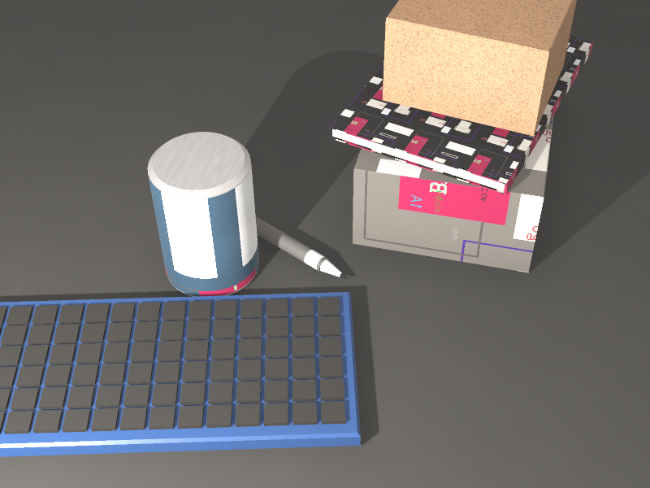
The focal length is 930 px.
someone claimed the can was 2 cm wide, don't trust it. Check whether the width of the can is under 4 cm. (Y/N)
N

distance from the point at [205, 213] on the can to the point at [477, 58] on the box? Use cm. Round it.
23 cm

